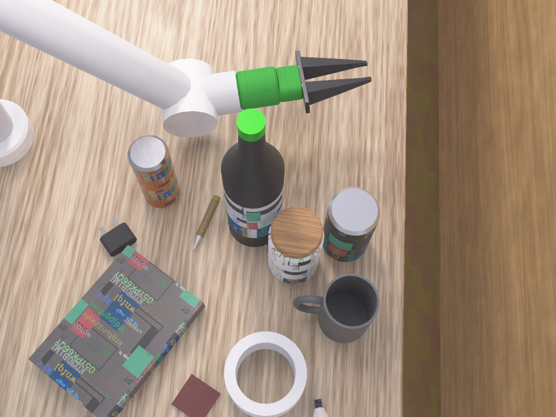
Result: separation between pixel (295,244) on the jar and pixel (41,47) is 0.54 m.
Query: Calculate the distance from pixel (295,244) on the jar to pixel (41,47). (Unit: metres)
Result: It's 0.54 m.
